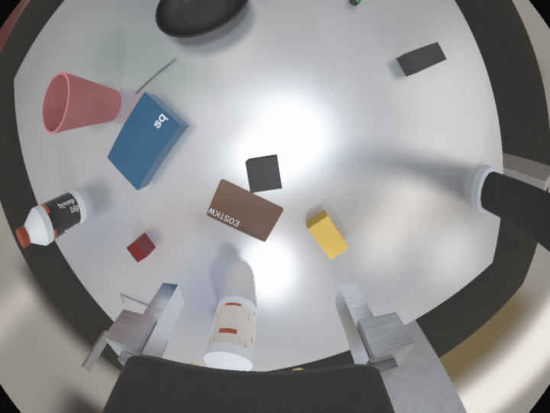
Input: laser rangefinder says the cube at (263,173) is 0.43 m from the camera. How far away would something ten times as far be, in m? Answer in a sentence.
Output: Going by the figure you gave, it's 4.3 m.
